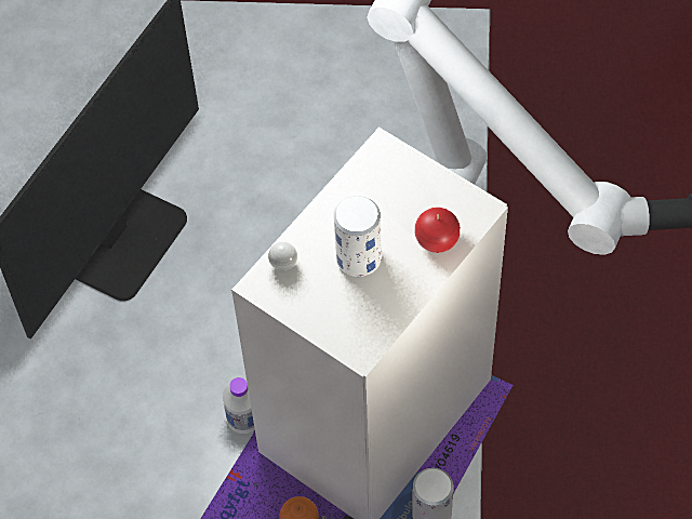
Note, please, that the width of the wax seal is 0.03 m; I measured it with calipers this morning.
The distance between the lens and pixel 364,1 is 4.64 m.
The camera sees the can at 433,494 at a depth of 2.79 m.
